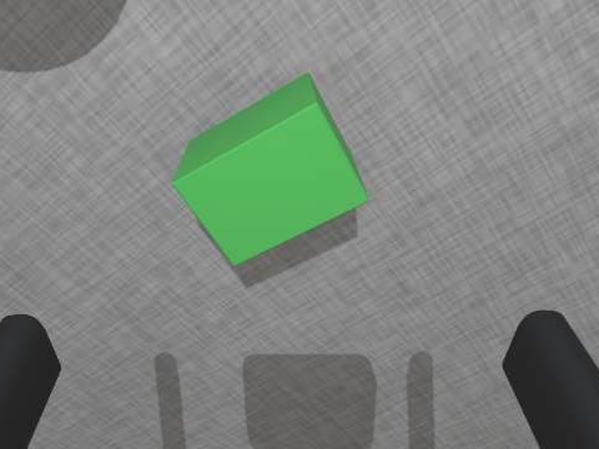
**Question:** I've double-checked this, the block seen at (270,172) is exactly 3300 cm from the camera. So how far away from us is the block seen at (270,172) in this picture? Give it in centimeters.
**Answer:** Roughly 17.1 cm. The 3300 cm figure must have the wrong number or unit.

